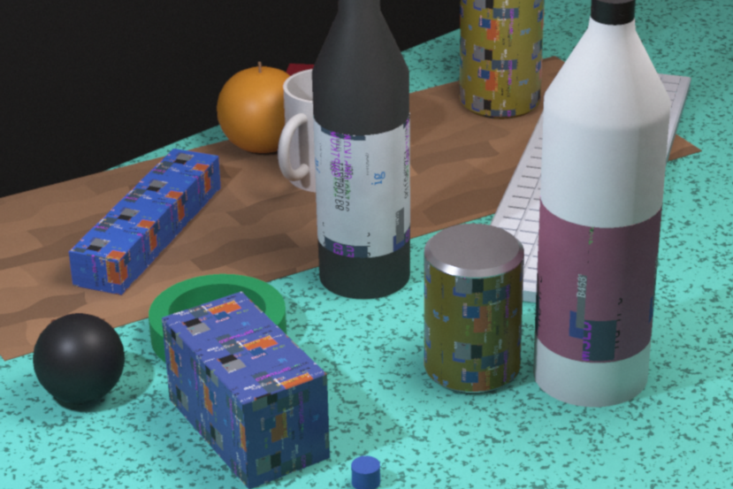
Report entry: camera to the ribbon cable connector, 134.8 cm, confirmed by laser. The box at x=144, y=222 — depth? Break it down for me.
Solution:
Real size ≈ 5.5 cm
Opposite edges: (123, 198), (168, 243)
Size in the image = √((168 - 123)² + (243 - 198)²) = 64 px
Focal length ≈ 1720 px
Distance from the camera = focal length · real size / size in the image = 1720 · 5.5 / 64 = 147.8 cm
